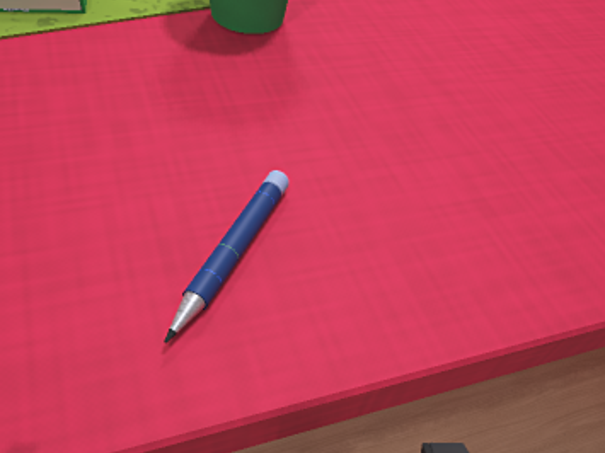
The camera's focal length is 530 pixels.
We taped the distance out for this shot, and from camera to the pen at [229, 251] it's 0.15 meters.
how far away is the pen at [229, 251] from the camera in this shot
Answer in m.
0.15 meters
